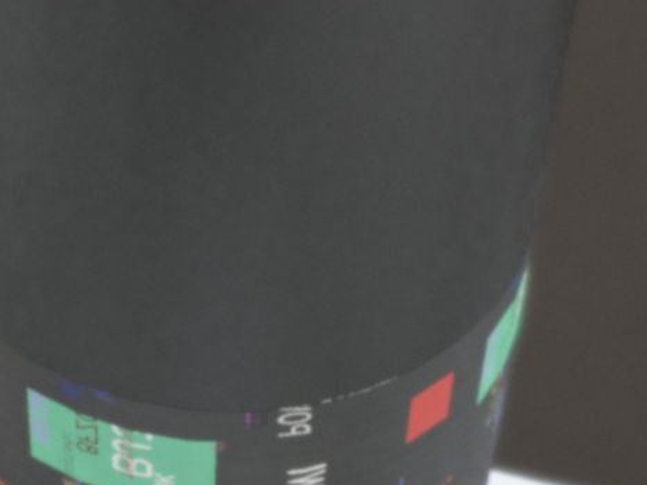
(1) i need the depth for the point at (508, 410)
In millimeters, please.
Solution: It's roughly 1054 mm from the lens.
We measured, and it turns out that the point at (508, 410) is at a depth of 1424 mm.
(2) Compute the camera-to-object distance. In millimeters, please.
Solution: I'll go with the given 1424 mm.
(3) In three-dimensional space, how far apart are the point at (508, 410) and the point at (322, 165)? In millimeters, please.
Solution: 1074 mm
